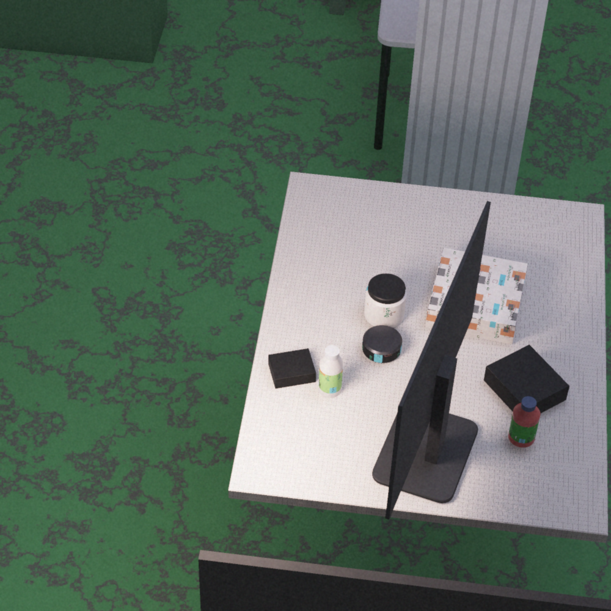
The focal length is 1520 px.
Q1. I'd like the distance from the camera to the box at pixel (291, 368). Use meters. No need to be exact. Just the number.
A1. 3.2

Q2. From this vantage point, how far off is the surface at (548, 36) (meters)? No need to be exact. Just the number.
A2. 5.5

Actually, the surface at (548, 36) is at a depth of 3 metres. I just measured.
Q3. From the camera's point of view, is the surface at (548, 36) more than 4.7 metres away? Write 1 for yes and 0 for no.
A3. 0

